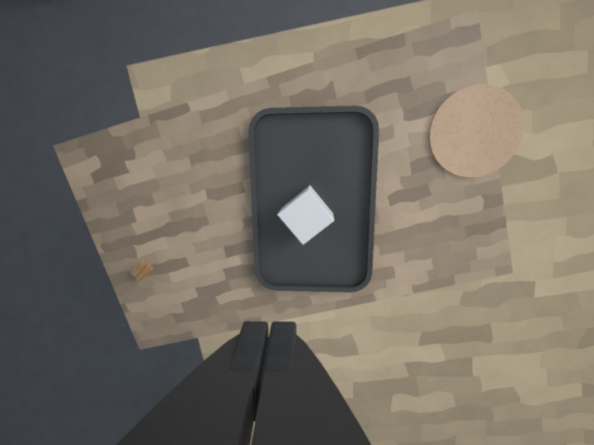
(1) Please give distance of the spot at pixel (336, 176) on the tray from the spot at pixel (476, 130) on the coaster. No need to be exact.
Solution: 7 in
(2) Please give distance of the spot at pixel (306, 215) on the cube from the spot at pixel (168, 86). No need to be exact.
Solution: 9 in
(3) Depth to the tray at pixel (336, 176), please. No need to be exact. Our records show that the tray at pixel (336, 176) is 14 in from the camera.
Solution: 14 in
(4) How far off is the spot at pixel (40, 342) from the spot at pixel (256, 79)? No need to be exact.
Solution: 71 in
